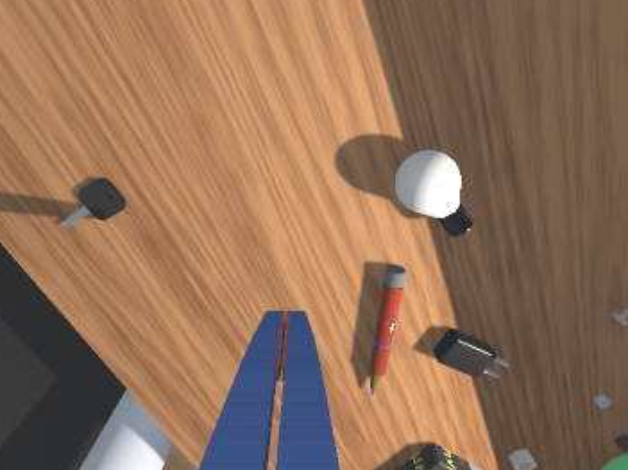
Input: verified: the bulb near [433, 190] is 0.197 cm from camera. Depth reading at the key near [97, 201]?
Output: 0.233m
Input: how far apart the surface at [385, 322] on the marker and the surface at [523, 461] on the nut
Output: 0.222m
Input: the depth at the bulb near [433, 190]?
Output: That 0.197 cm doesn't fit this picture. I'd estimate 0.197m.
